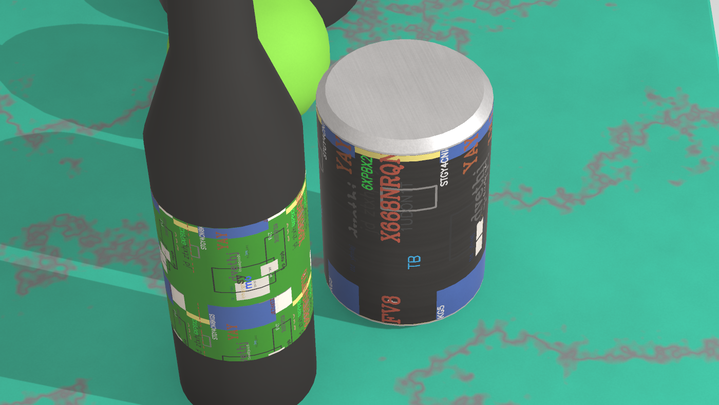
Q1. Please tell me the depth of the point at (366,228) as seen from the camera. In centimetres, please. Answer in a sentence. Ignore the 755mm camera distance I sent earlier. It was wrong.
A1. The z-distance from the camera to the point at (366,228) is 64.5 centimetres.

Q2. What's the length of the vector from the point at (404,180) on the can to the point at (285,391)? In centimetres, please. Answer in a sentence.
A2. A straight line from the point at (404,180) on the can to the point at (285,391) would be 10.3 centimetres long.

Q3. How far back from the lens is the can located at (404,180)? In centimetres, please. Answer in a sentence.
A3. The camera sees the can located at (404,180) at a depth of 62.1 centimetres.

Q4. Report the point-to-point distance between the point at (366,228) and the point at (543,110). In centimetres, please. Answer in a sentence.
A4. In the real scene, the point at (366,228) and the point at (543,110) are separated by 18.4 centimetres, point to point.

